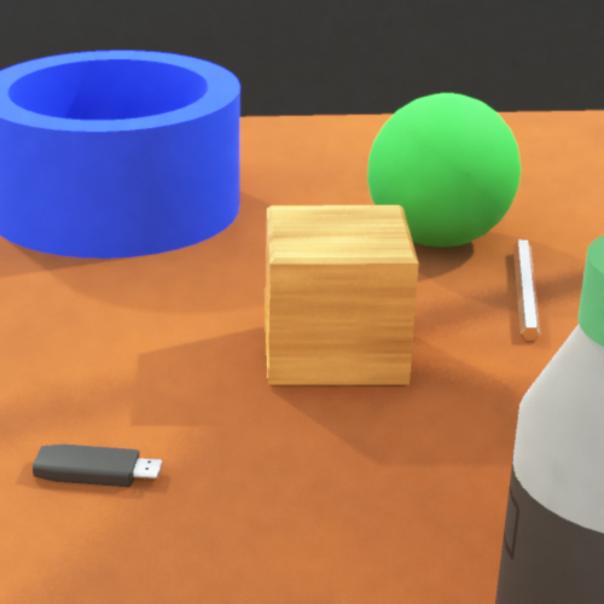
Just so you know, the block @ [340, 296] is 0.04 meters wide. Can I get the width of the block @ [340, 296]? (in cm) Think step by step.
Real size ≈ 4.0 cm (from the question)
There's nothing to calculate: the width is 4.0 cm.
